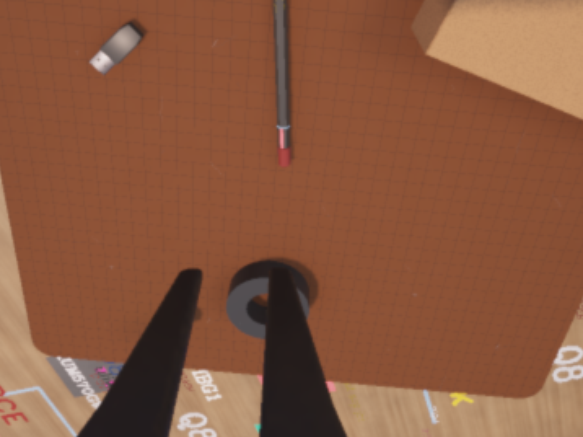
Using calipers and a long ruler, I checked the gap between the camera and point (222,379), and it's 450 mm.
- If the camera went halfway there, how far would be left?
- 225 mm
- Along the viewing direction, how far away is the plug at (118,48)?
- about 283 mm
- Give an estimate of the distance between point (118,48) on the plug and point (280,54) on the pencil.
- about 87 mm
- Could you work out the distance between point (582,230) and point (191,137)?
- about 251 mm
